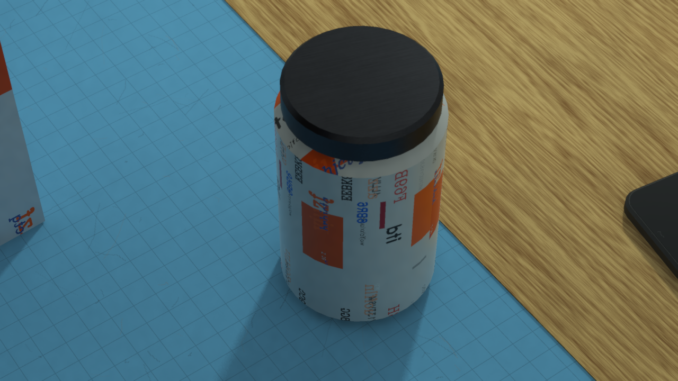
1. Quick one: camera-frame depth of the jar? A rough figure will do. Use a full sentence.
The distance between the lens and the jar is 59 centimetres.
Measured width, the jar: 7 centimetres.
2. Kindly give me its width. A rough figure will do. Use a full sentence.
The span of the jar from edge to edge is 7 centimetres.
